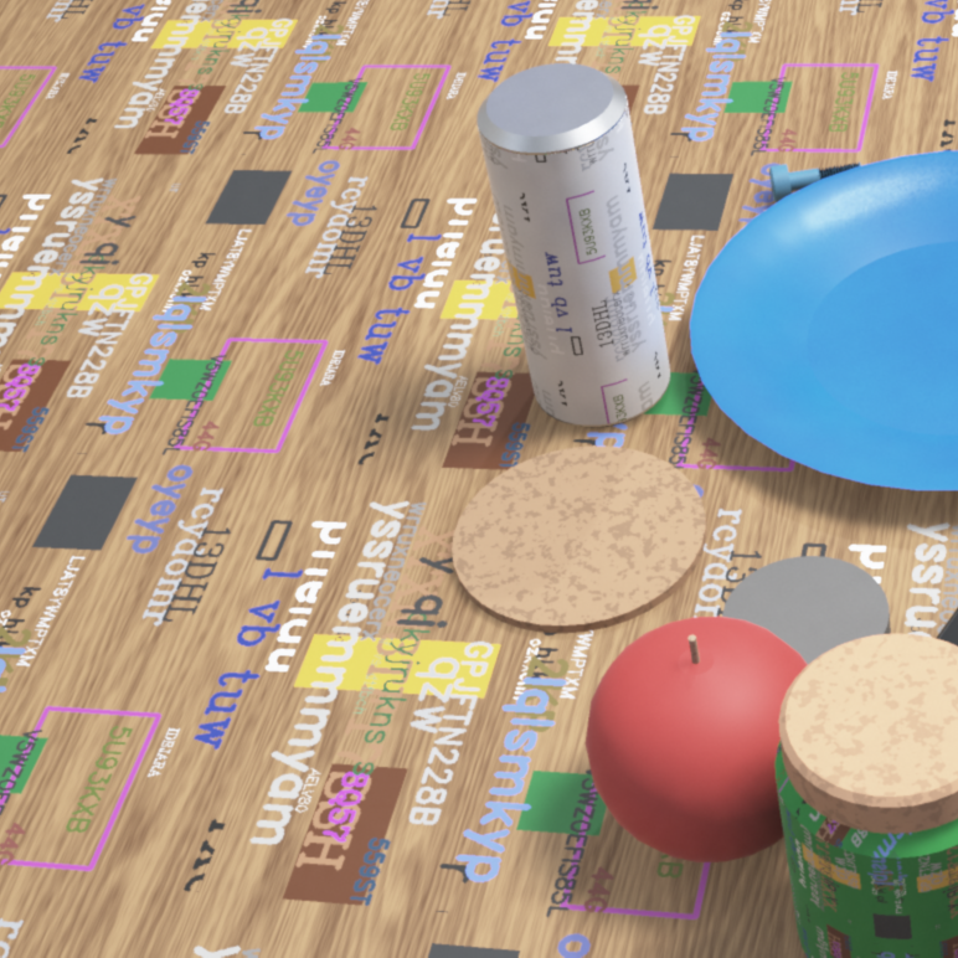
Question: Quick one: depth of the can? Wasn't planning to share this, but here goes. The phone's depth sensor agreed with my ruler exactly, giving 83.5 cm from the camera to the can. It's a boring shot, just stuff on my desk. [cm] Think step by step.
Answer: Distance from the camera = 83.5 cm (given)
There's nothing to calculate: the depth is 83.5 cm.
